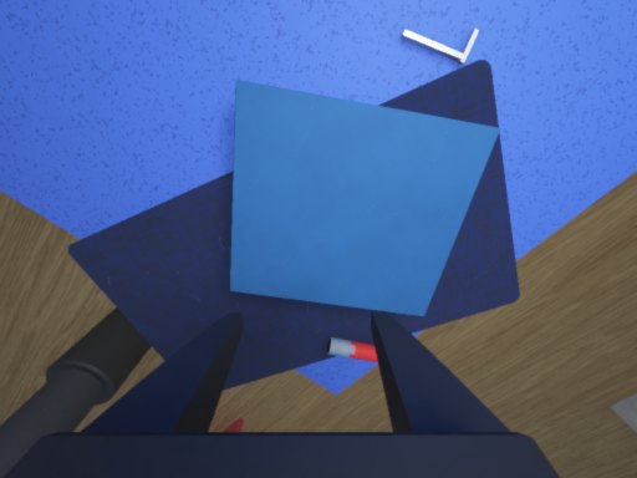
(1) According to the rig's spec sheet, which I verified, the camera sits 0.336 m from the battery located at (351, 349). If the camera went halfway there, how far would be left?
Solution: 0.168 m
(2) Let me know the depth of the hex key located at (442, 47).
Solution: ~0.217 m
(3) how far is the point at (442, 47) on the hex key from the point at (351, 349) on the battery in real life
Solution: ~0.335 m
